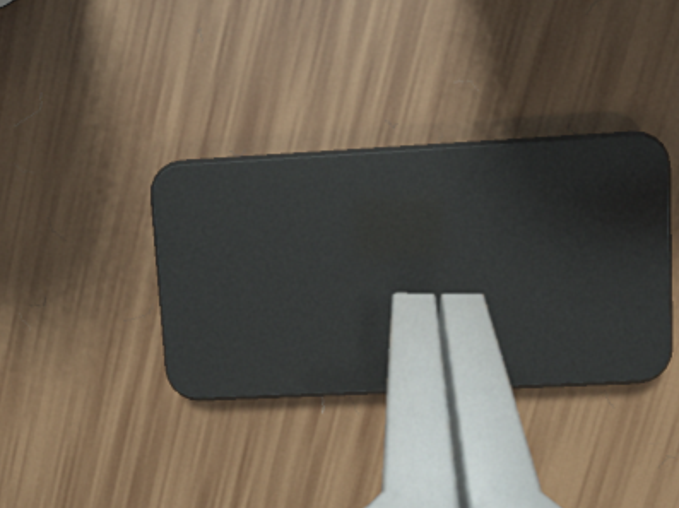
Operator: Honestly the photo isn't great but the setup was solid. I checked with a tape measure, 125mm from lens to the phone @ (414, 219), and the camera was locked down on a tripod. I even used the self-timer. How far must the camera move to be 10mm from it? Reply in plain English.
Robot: That comes to 115mm.
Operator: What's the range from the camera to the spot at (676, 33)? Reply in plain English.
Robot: 123mm from the camera.
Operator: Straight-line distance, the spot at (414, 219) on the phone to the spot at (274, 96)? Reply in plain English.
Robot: I get 47mm.
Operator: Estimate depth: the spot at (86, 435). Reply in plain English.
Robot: 144mm from the camera.
